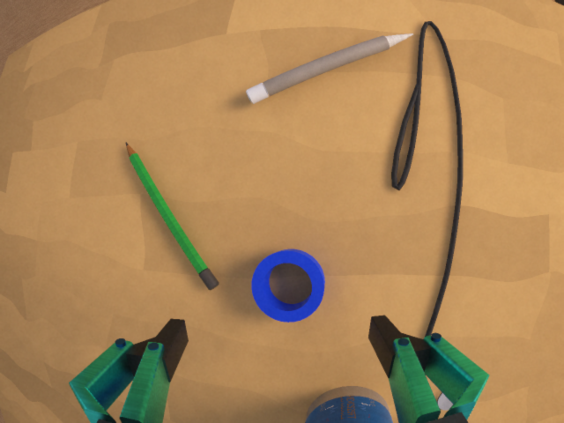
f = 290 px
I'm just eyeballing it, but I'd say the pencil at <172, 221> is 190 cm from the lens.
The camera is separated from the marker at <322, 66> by 19.6 cm.
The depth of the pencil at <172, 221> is 21 cm.
